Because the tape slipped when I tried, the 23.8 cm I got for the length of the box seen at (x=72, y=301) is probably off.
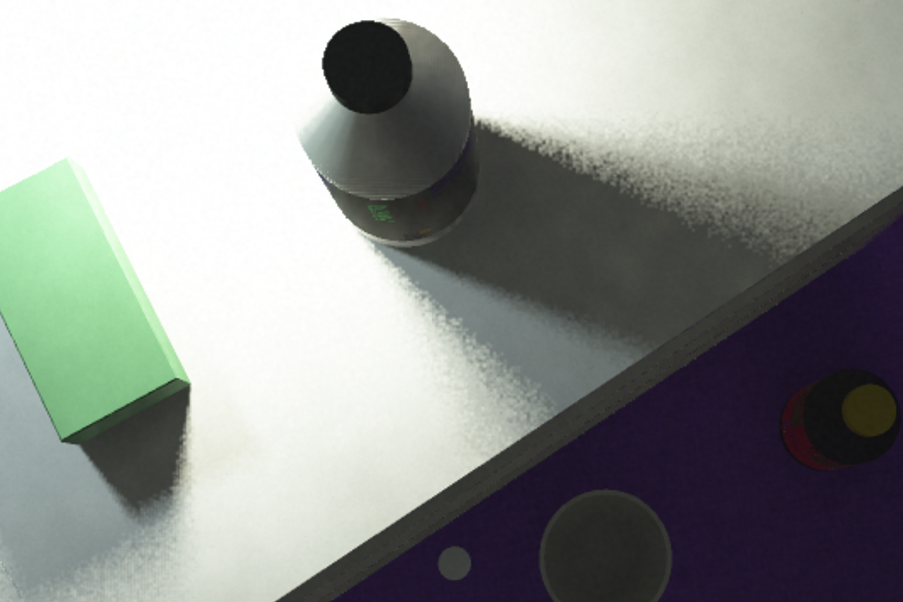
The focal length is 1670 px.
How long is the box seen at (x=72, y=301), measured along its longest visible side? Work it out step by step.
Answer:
Depth ≈ 70.2 cm
Endpoints: (12, 184), (128, 416)
Size in pixels = √((128 - 12)² + (416 - 184)²) = 259 px
Real size = depth × size in pixels / focal length = 70.2 × 259 / 1670 = 10.9 cm
